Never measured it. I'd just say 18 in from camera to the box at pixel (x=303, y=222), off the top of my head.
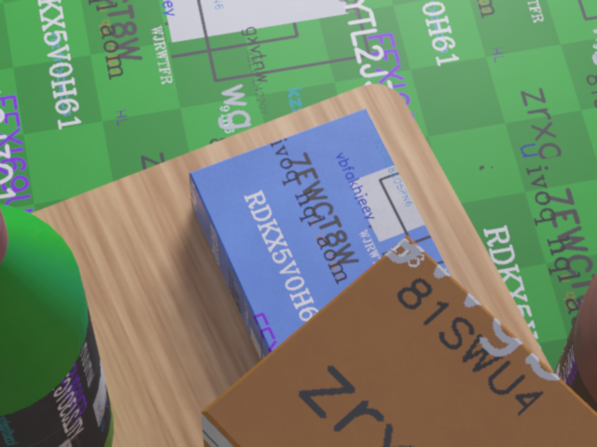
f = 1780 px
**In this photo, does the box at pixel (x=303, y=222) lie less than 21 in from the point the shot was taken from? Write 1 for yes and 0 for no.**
0

